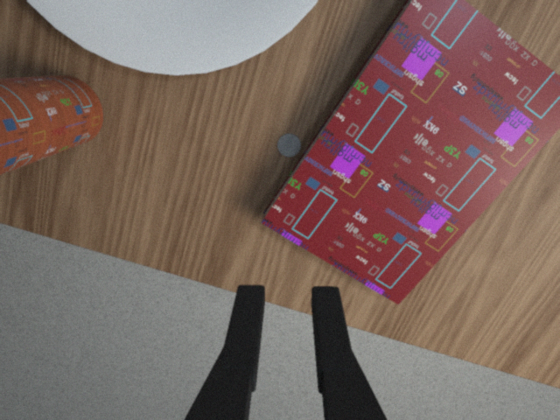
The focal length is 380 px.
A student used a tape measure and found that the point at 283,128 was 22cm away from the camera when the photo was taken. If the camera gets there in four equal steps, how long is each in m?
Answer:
0.055
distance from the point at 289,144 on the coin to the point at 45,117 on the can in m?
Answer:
0.122
